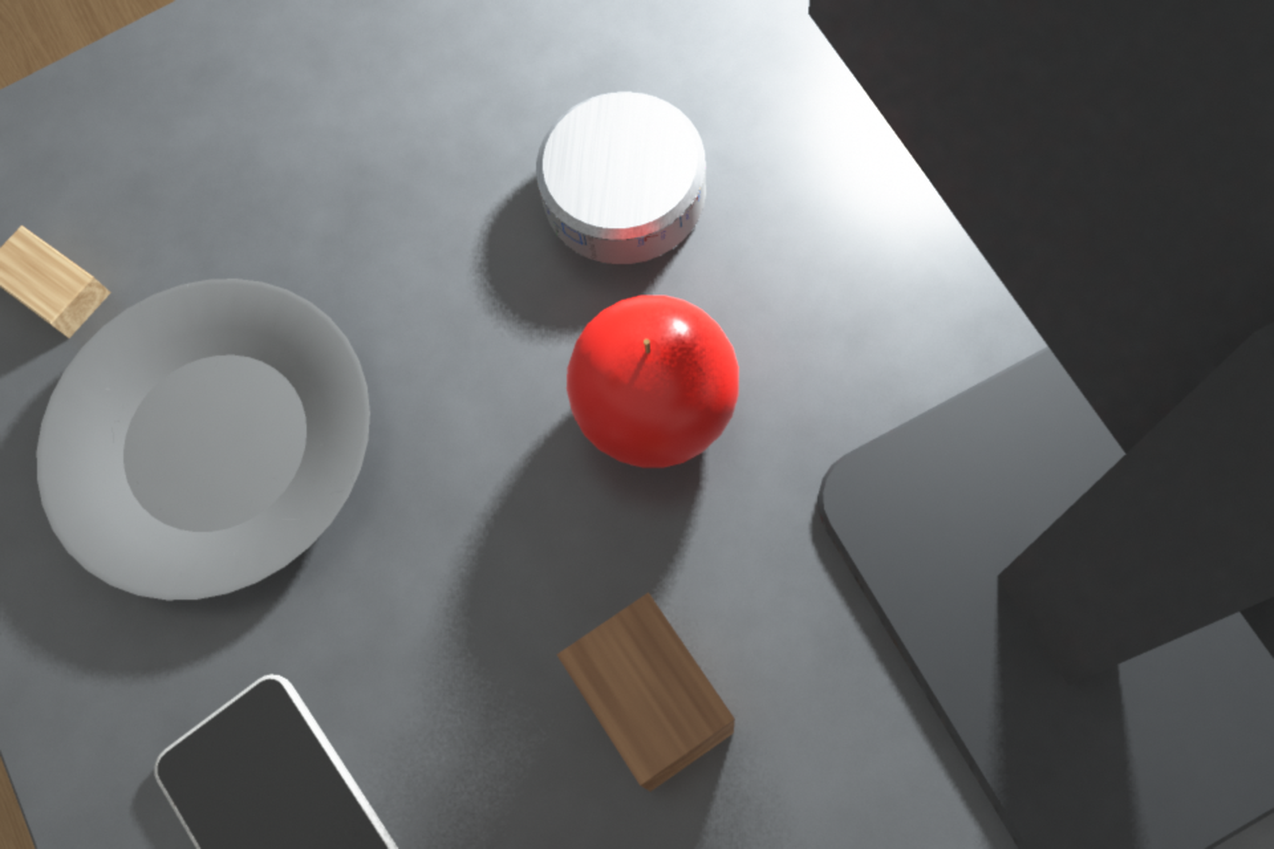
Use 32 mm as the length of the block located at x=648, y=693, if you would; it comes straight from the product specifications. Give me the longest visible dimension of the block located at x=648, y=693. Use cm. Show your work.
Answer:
Actual size = 3.2 cm (as stated)
Answer: 3.2 cm
